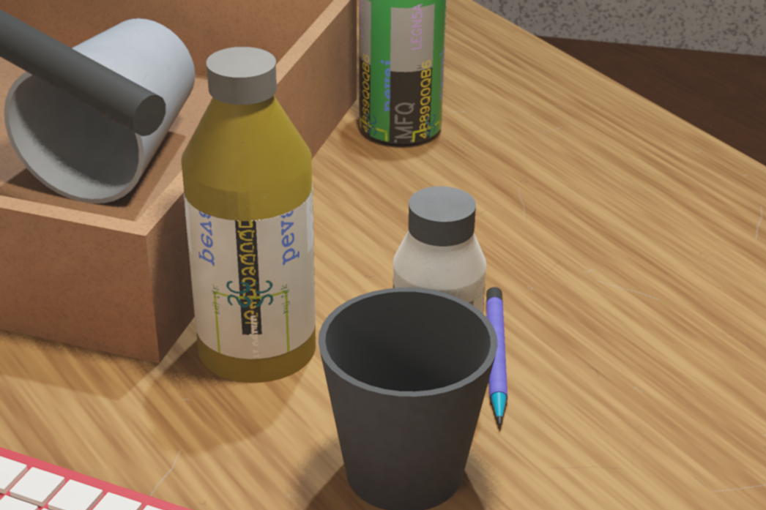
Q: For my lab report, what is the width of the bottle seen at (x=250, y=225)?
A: 0.058 meters
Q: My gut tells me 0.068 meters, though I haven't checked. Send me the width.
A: 0.058 meters
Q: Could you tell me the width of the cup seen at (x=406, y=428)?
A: 0.067 meters
